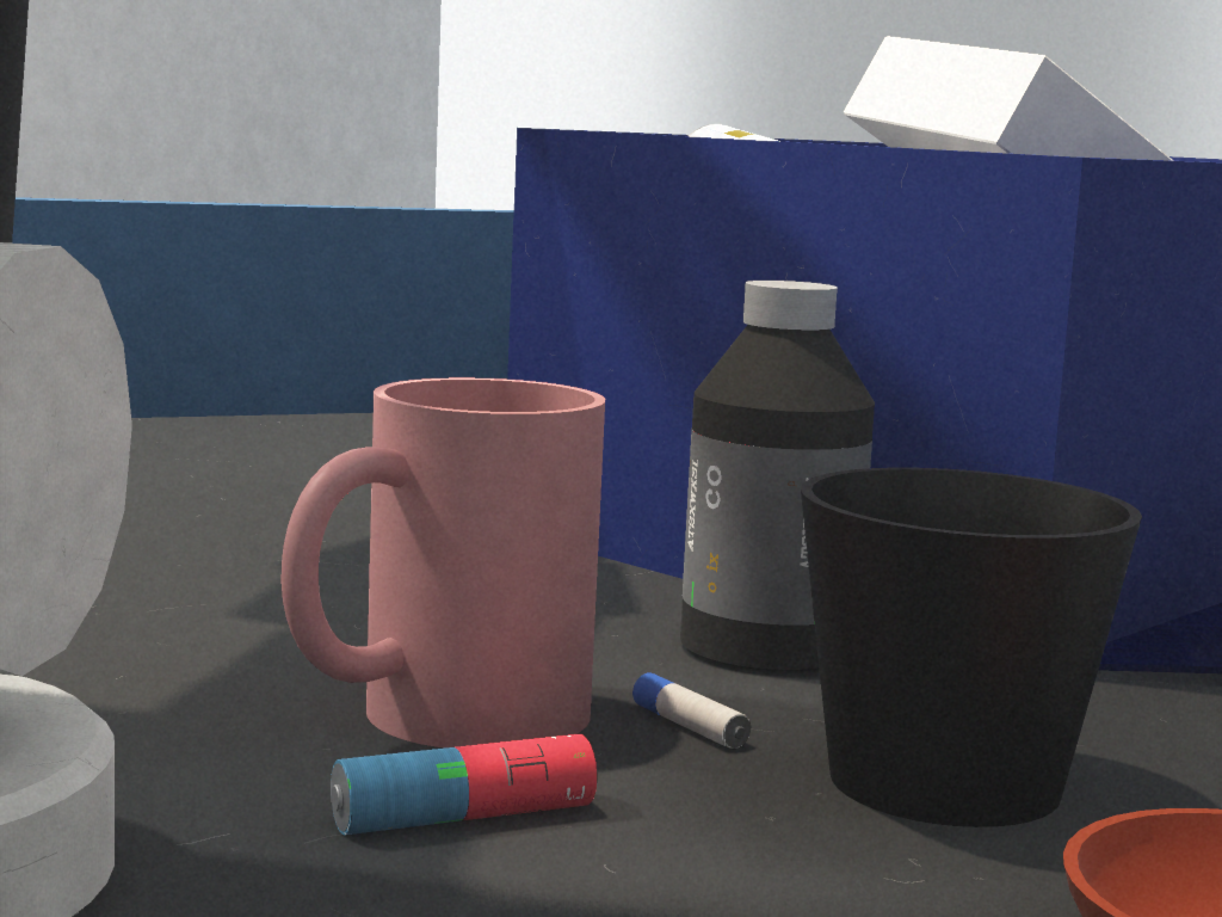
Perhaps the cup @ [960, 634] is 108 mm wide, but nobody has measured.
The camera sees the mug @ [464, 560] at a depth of 499 mm.
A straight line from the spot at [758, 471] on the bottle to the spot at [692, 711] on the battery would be 90 mm long.
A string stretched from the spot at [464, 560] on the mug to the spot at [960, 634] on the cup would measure 136 mm.
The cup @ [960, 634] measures 73 mm across.
